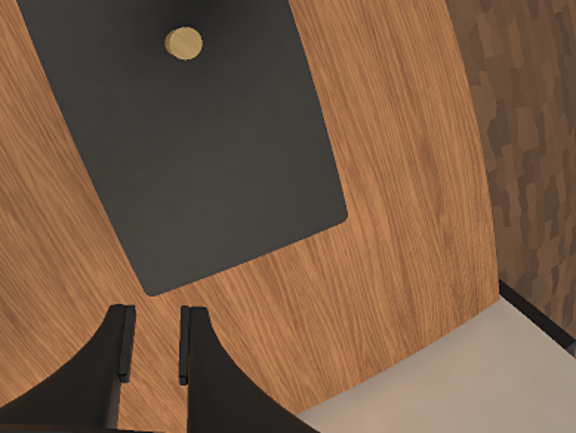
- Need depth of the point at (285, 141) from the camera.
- The z-distance from the camera to the point at (285, 141) is 39.6cm.
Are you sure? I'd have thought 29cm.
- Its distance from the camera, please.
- The distance between the lens and the point at (285, 141) is 39.6cm.
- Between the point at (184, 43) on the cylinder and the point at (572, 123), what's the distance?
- The 3D distance between the point at (184, 43) on the cylinder and the point at (572, 123) comes to 174.1cm.
